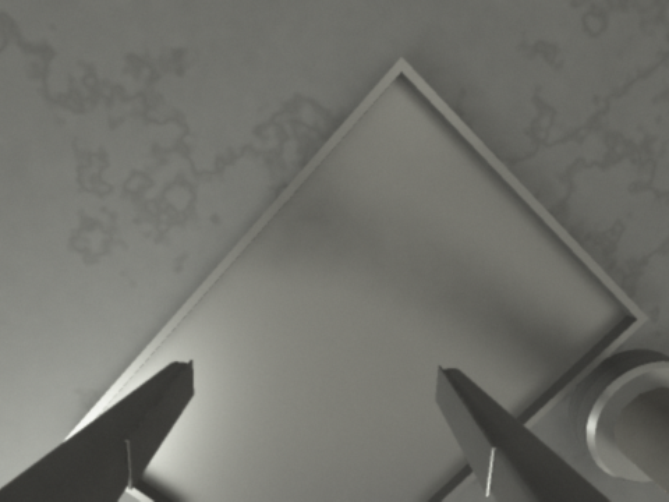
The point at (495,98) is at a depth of 20 centimeters.
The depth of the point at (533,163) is 21 centimeters.
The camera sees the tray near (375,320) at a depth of 22 centimeters.
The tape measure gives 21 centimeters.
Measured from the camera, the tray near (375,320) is 21 centimeters away.
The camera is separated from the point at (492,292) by 21 centimeters.
